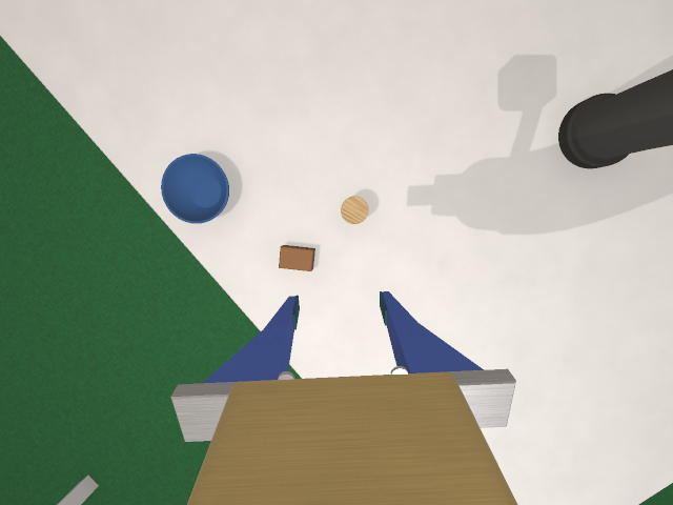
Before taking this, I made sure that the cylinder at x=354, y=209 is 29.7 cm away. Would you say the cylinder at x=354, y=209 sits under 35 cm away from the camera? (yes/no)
Yes
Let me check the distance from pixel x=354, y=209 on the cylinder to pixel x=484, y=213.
13.9 cm
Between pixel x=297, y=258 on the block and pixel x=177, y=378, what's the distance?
75.2 cm
